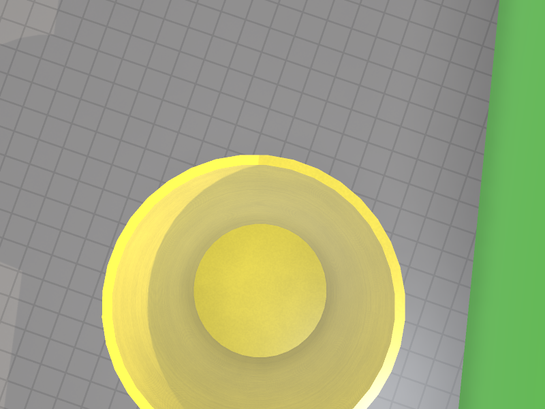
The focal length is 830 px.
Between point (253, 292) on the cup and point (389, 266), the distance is 11.8 centimeters.
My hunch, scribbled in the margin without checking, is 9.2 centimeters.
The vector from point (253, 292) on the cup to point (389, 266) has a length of 11.8 centimeters.
